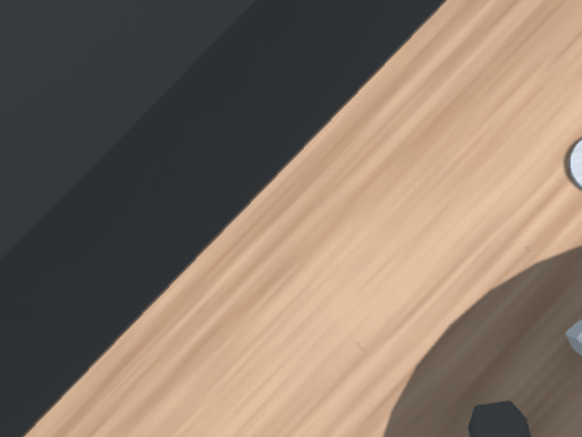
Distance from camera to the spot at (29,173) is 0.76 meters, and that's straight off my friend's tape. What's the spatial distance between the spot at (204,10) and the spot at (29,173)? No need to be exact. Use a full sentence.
A string stretched from the spot at (204,10) to the spot at (29,173) would measure 0.25 meters.
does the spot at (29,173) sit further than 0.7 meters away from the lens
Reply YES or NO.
YES.
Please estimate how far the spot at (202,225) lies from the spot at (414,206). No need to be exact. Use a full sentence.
The direct distance between the spot at (202,225) and the spot at (414,206) works out to 0.75 meters.
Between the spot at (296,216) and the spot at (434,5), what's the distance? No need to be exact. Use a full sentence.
Measured point to point, the spot at (296,216) and the spot at (434,5) are 0.91 meters apart.
